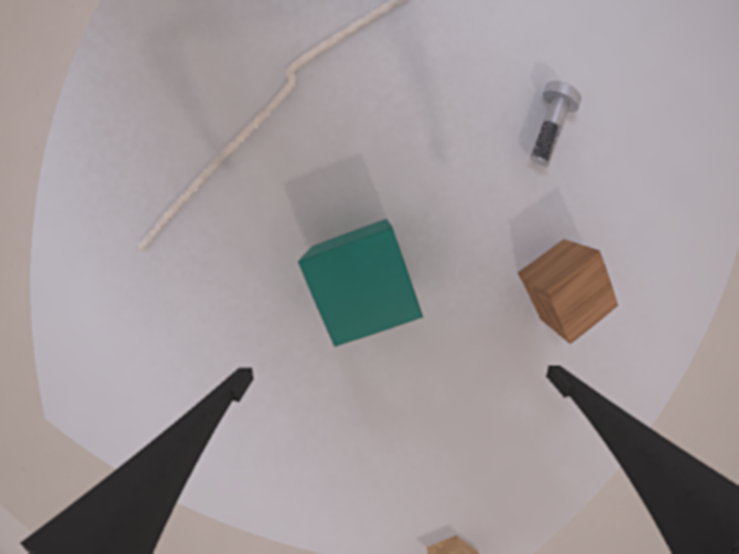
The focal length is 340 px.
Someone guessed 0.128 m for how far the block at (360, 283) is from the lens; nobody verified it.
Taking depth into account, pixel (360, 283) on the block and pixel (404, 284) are 0.019 m apart.
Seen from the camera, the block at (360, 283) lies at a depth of 0.146 m.
